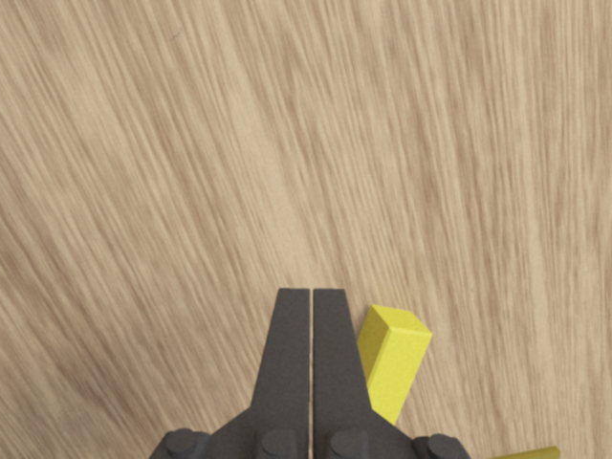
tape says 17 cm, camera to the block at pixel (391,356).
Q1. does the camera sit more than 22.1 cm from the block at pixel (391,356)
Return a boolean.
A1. false

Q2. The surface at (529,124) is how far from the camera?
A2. roughly 17.7 cm

